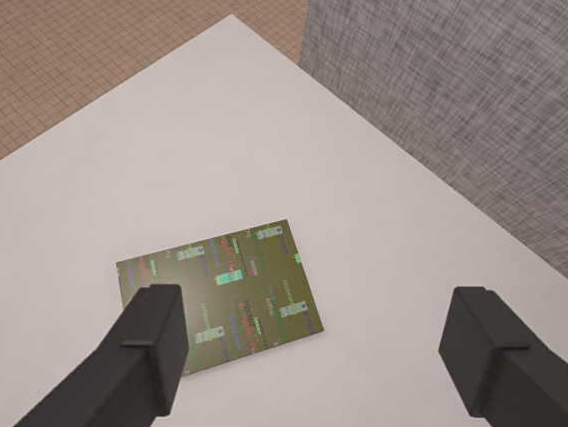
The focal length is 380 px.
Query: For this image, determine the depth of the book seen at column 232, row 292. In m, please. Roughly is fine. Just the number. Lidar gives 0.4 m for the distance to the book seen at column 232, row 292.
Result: 0.4
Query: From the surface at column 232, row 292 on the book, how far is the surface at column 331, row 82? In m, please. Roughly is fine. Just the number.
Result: 0.59
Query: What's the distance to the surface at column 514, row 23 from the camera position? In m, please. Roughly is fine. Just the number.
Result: 0.51
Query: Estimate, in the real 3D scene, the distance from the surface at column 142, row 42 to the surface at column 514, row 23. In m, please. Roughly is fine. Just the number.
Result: 1.39
